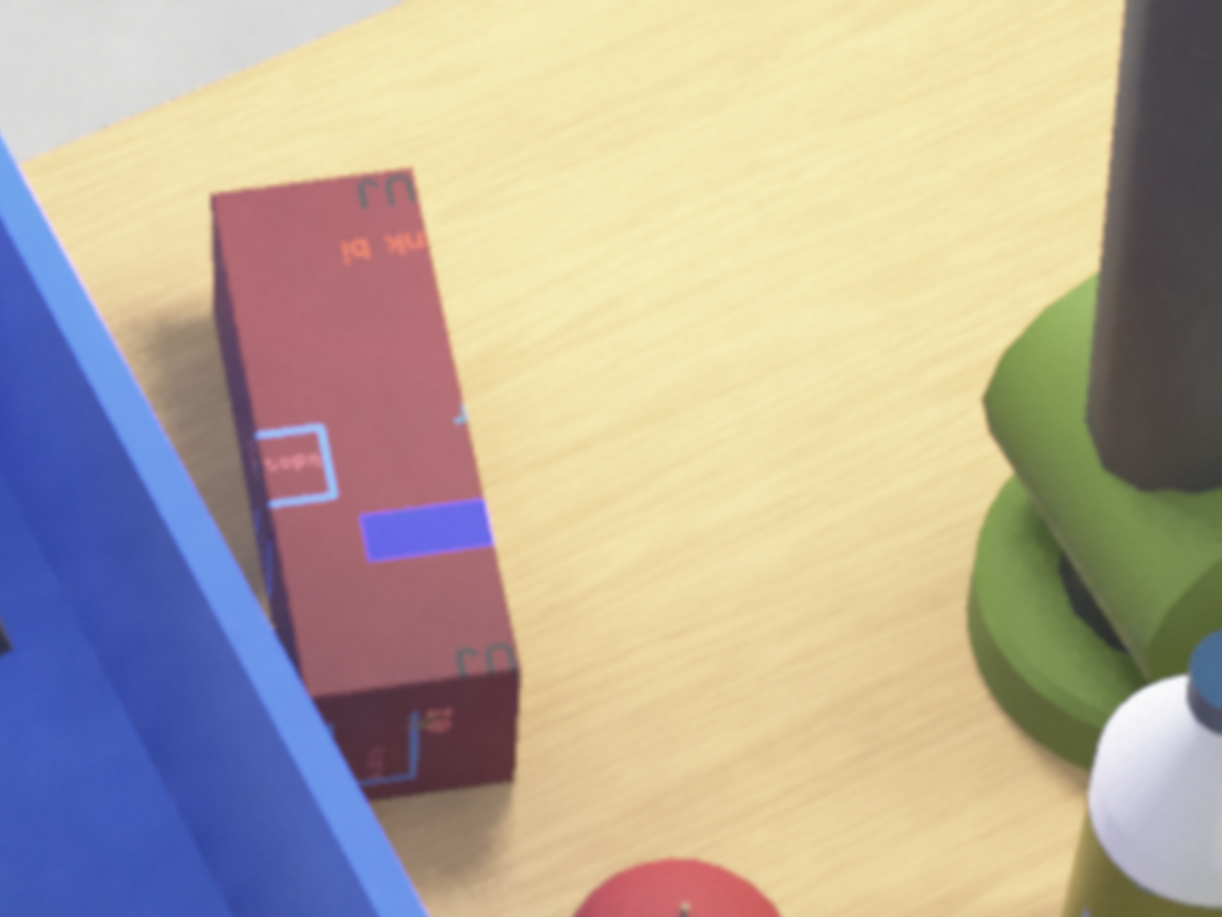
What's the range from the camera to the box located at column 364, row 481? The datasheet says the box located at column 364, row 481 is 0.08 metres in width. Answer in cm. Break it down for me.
Actual span ≈ 8.0 cm (given)
Endpoints: (250, 511), (476, 462)
Span in the image = sqrt((476 - 250)^2 + (511 - 462)^2) = 231 px
Focal length ≈ 5320 px
Depth = focal length * actual span / span in the image = 5320 * 8.0 / 231 = 184.2 cm
